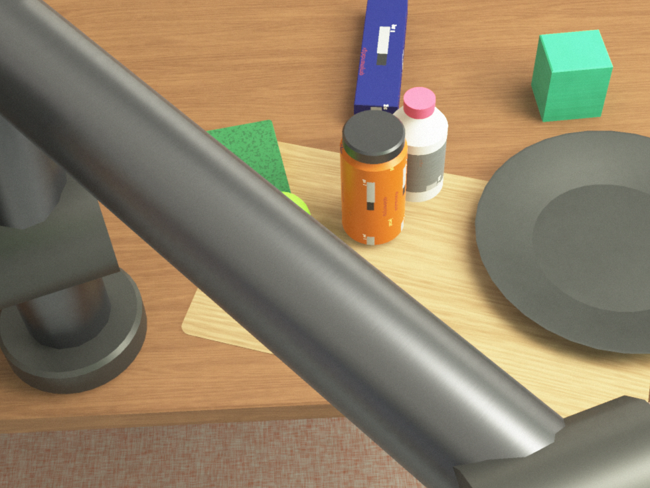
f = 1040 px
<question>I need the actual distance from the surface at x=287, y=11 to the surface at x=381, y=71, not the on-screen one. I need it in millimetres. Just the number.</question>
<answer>183</answer>
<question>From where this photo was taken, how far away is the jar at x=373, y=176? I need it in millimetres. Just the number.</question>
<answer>937</answer>
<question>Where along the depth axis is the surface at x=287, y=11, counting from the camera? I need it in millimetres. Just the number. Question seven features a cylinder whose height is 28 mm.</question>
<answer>1245</answer>
